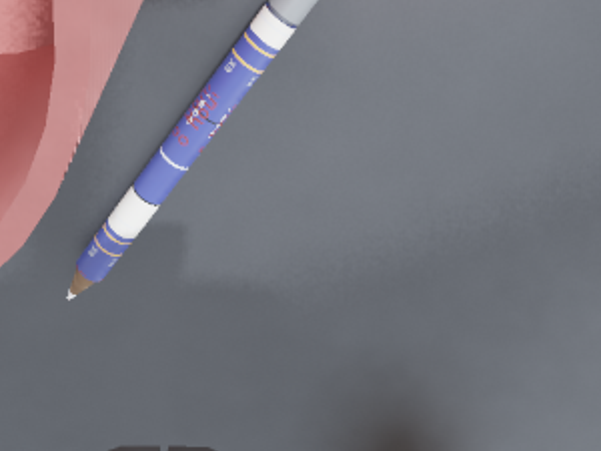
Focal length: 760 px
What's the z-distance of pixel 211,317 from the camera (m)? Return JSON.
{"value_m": 0.192}

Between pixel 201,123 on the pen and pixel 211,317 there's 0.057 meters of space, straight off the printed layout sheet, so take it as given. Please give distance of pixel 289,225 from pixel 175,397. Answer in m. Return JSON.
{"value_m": 0.063}

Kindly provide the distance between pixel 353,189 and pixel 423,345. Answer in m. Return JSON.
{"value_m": 0.051}

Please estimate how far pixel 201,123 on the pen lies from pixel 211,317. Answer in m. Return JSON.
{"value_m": 0.057}

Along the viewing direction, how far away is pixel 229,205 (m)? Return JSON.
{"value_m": 0.174}

